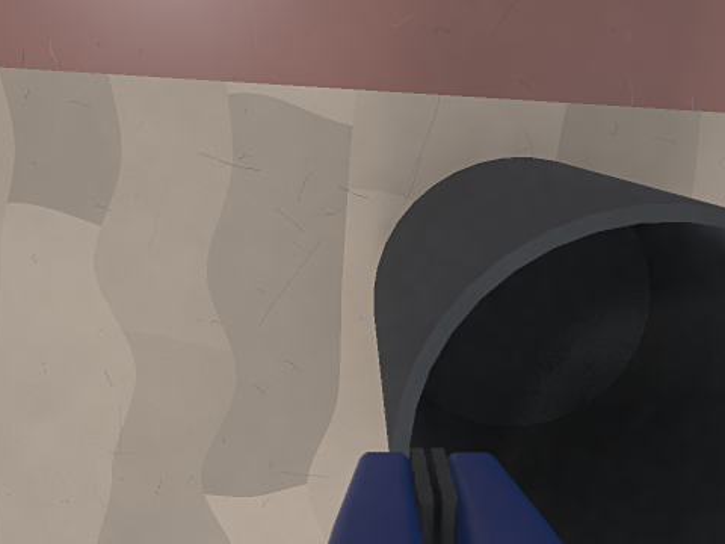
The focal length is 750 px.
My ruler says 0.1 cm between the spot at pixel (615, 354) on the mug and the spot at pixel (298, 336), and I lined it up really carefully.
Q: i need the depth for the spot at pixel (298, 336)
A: approx. 0.238m
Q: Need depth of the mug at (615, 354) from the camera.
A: approx. 0.236m
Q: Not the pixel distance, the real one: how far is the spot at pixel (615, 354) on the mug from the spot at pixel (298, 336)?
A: 0.1 cm can't be right. It looks like about 0.101m.
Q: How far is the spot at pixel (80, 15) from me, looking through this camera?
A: approx. 0.216m
